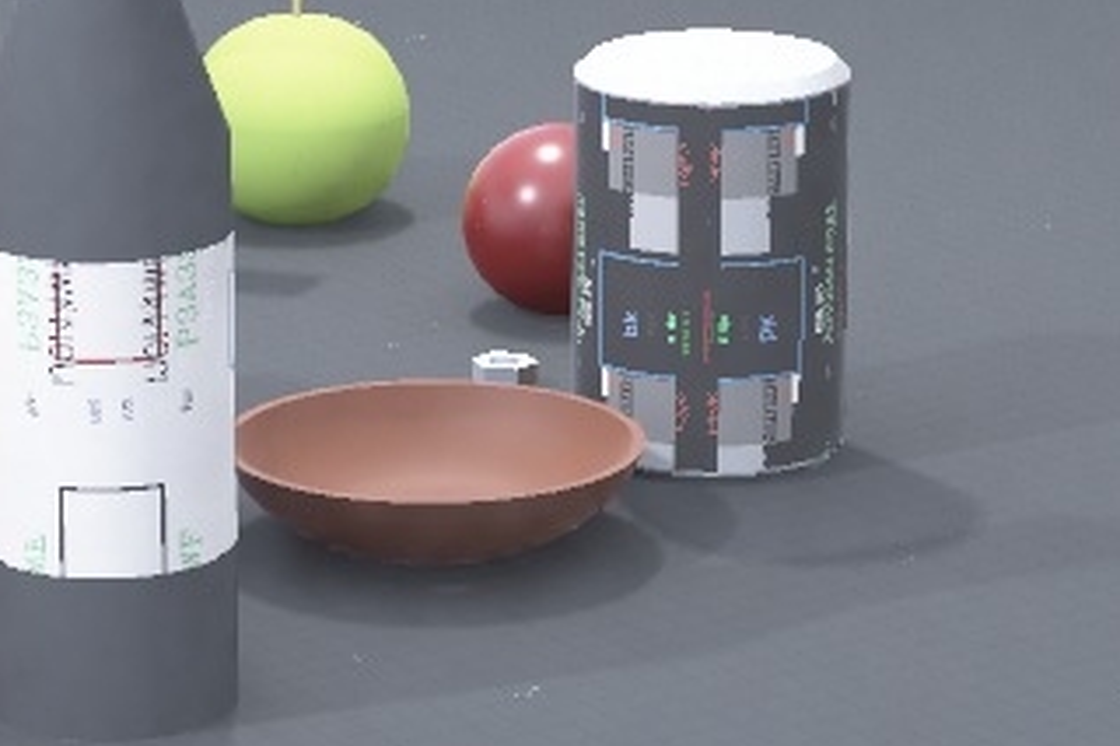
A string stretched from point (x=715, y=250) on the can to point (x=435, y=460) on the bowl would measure 0.09m.
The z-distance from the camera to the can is 1.39m.
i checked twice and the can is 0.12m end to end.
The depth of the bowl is 1.39m.
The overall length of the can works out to 0.12m.
